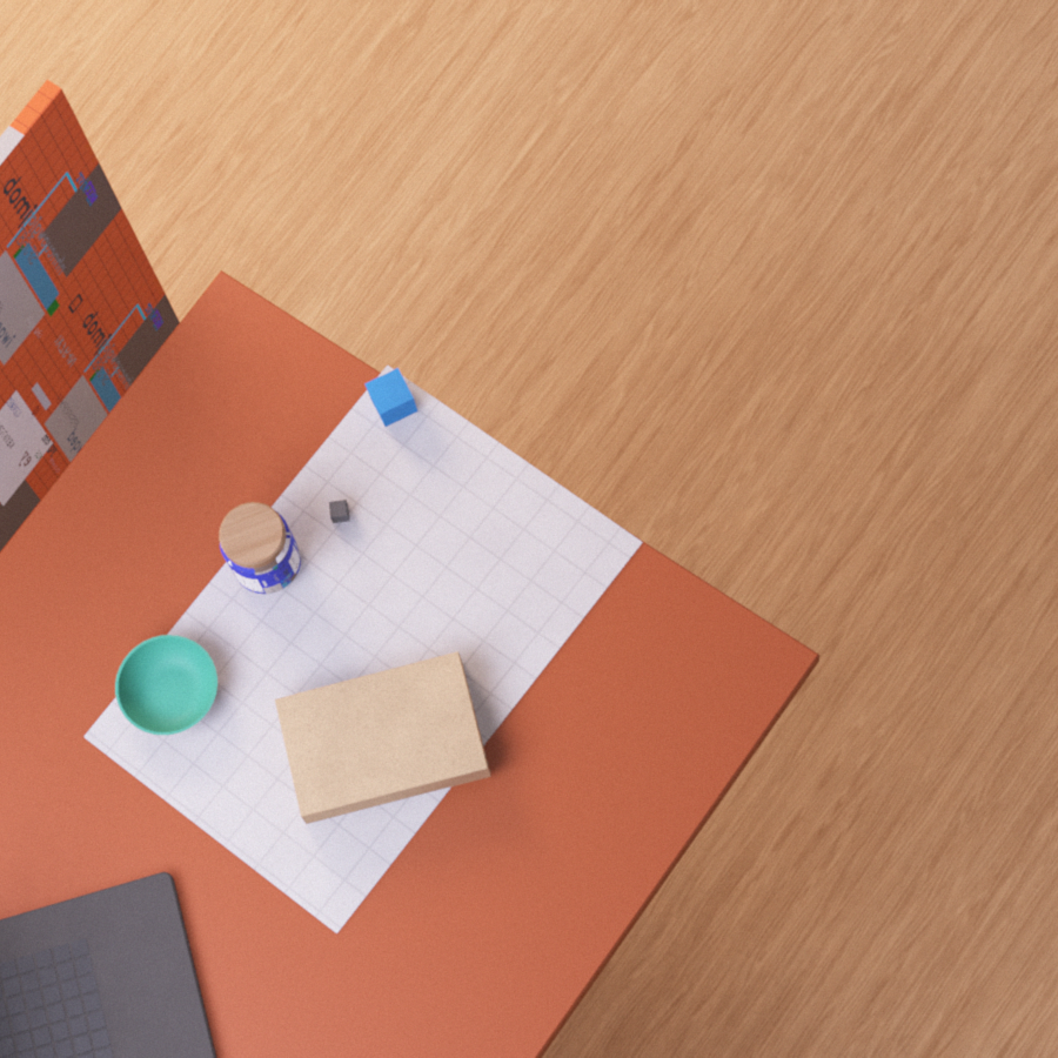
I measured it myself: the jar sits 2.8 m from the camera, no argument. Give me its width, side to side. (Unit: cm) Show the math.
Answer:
Distance ≈ 280.0 cm (your figure)
Edge pixels: (228, 563), (290, 532)
Span in pixels = √((290 − 228)² + (563 − 532)²) = 69 px
Focal length ≈ 2710 px
True span = distance × span in pixels / focal length = 280.0 × 69 / 2710 = 7.1 cm
